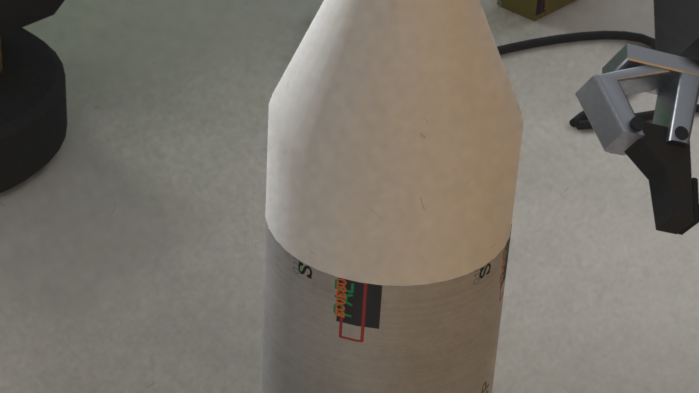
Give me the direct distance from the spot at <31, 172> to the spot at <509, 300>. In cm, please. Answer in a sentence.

They're about 23.2cm apart.

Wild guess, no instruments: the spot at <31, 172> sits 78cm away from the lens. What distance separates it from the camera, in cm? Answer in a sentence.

It's about 83.3cm away.

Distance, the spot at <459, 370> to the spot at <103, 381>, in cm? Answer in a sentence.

They're about 21.4cm apart.

